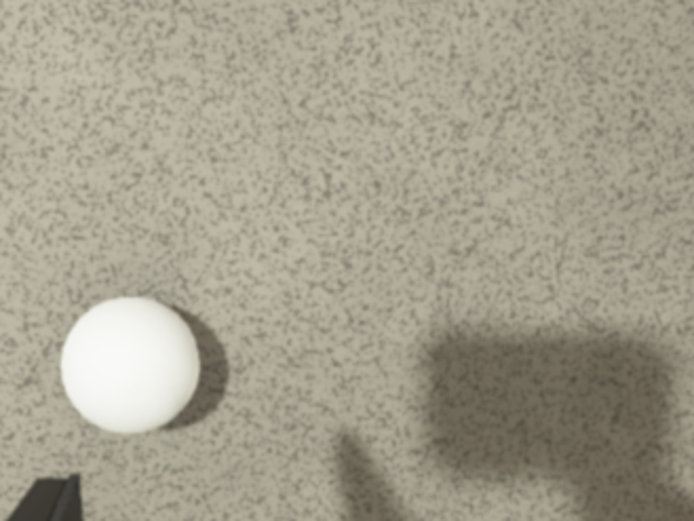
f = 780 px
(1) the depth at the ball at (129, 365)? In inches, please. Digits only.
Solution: 8
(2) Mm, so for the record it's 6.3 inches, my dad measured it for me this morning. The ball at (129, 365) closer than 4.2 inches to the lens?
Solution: no
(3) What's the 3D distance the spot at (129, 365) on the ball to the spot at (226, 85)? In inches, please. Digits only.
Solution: 2.8
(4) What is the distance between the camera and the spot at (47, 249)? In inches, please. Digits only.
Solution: 7.2
